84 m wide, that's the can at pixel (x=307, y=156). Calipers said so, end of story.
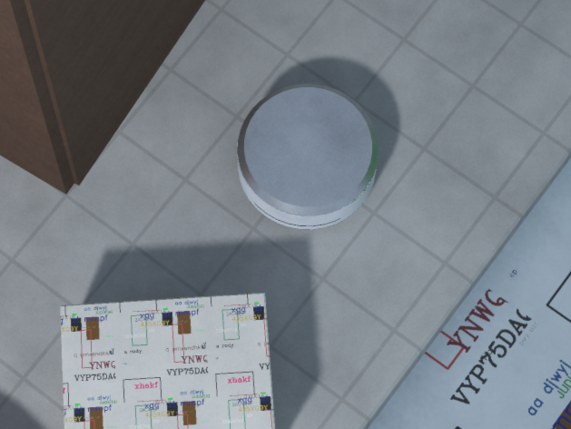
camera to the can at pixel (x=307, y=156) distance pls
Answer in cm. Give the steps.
84 m can't be right, so I'll go by the picture.
Real size ≈ 8.4 cm
Edges: (238, 156), (378, 156)
Size in the image = 378 - 238 = 140 px
Focal length ≈ 1860 px
Distance from the camera = focal length × real size / size in the image = 1860 × 8.4 / 140 = 111.6 cm
